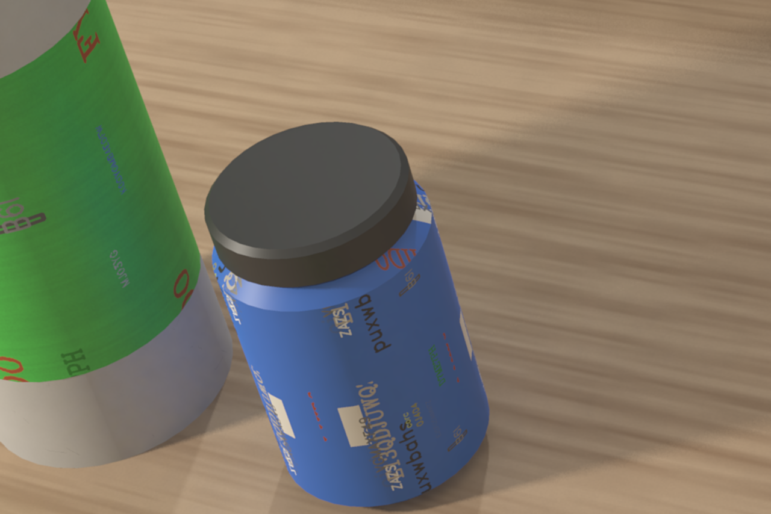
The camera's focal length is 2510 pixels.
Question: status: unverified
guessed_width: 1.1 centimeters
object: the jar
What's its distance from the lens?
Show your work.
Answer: Actual size ≈ 6.7 cm
Endpoints: (244, 353), (451, 276)
Size in the image = √((451 − 244)² + (353 − 276)²) = 221 px
Distance = focal length × actual size / size in the image = 2510 × 6.7 / 221 = 76.1 cm
